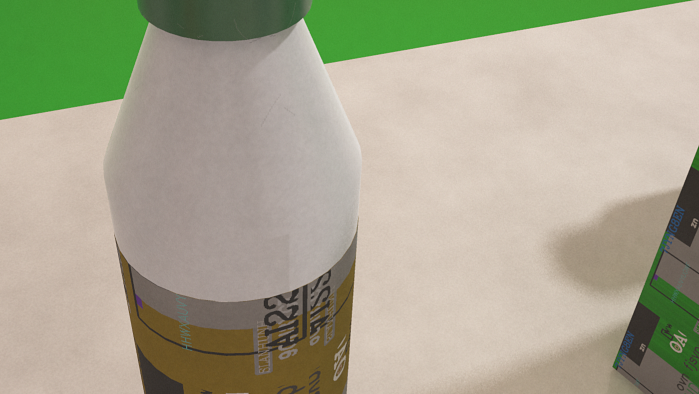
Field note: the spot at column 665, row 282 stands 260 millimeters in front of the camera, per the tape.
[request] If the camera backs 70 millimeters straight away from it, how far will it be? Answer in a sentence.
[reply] It works out to 330 millimeters.
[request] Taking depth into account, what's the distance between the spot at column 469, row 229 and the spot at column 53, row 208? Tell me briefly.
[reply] 173 millimeters
